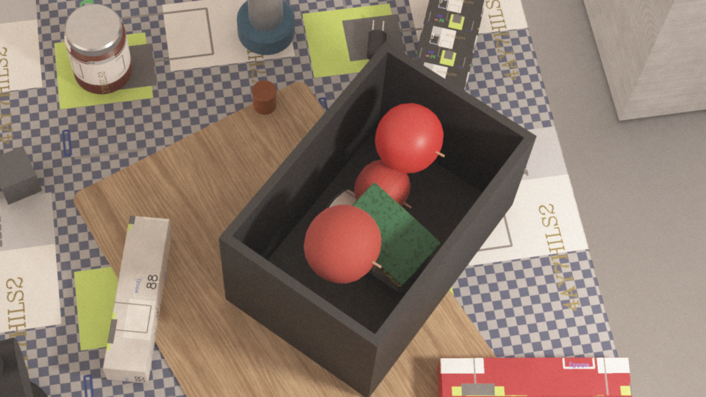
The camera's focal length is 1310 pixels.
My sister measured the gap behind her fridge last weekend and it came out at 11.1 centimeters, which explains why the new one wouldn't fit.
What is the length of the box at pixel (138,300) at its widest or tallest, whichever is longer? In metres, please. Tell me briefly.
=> Somewhere around 0.19m.
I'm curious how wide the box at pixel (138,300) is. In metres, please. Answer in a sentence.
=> I'd estimate 0.05m.
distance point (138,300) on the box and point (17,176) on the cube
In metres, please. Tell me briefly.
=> Somewhere around 0.21m.
